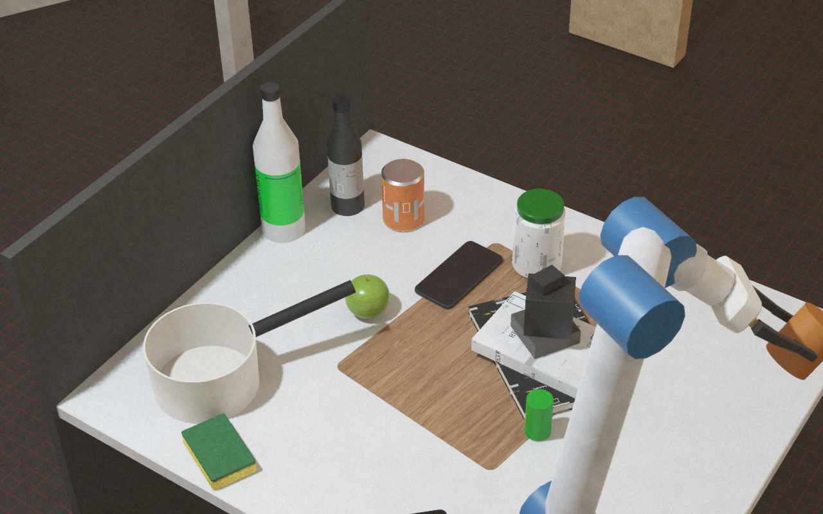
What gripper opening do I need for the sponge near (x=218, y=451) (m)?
0.08
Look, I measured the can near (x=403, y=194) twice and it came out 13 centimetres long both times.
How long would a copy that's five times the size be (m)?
0.65
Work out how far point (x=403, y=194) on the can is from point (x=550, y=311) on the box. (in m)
0.41
